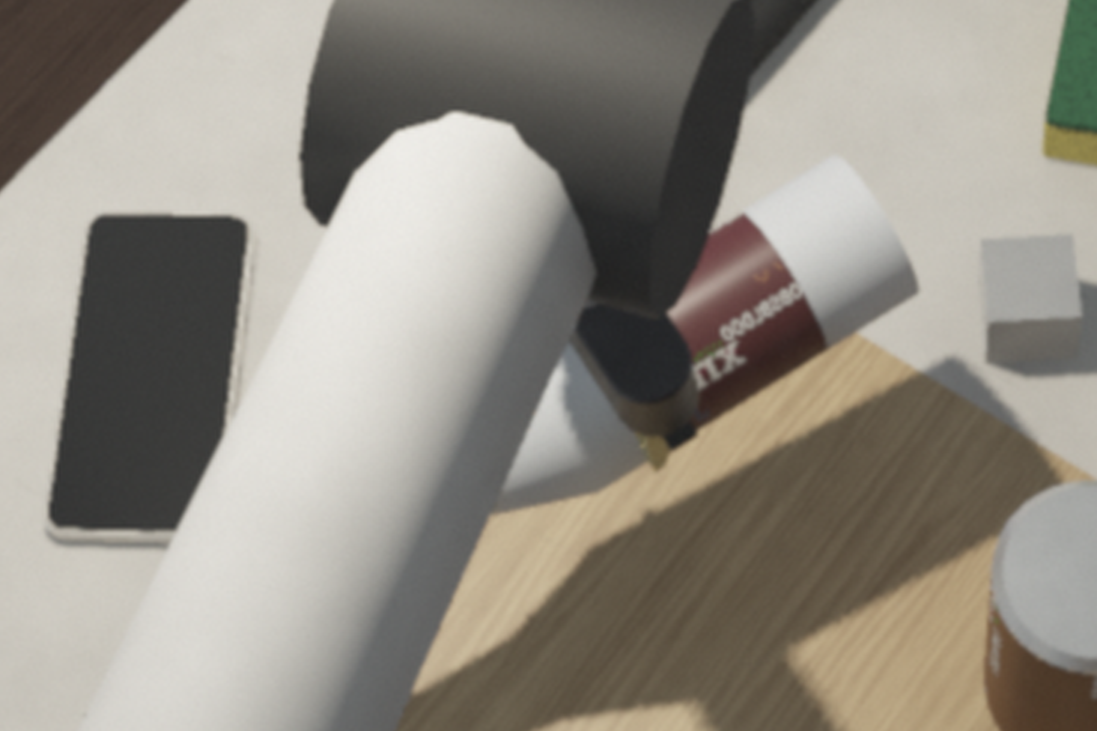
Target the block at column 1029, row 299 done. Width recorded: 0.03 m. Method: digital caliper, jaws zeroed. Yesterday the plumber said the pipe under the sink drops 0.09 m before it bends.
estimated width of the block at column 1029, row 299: 0.03 m
